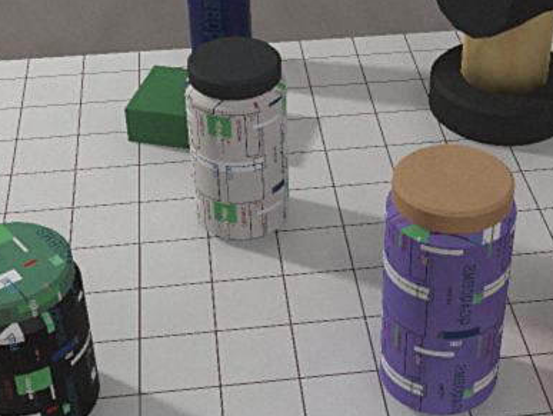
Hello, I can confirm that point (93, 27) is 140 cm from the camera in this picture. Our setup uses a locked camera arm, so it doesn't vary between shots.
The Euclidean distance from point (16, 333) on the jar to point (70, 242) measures 21.4 cm.
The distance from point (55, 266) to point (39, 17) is 81 cm.
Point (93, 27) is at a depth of 140 cm.
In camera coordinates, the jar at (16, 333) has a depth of 62.2 cm.
